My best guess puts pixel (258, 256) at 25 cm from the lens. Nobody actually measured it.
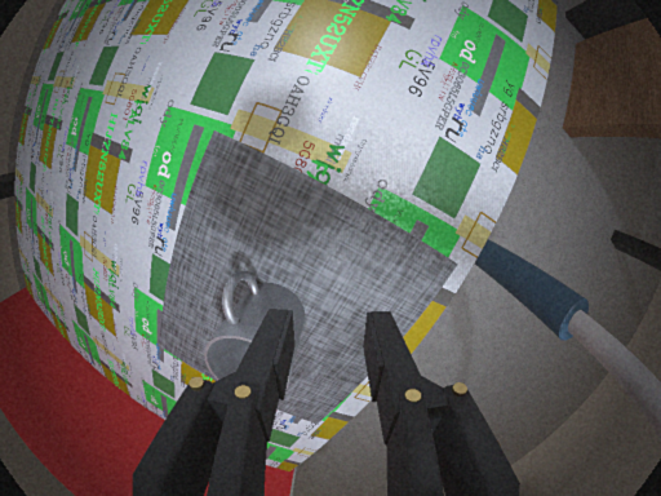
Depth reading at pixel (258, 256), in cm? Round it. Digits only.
28

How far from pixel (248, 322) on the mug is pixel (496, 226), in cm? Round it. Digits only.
123

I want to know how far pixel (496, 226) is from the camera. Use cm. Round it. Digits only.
102

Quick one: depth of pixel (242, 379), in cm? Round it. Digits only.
6

